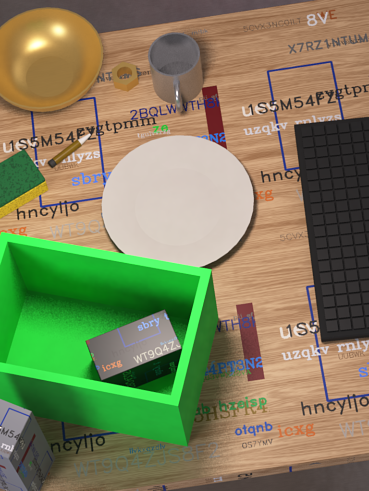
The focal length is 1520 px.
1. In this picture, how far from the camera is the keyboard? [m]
~2.26 metres
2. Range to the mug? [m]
~2.4 metres
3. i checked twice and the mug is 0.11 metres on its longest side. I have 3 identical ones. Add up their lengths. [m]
0.33 metres
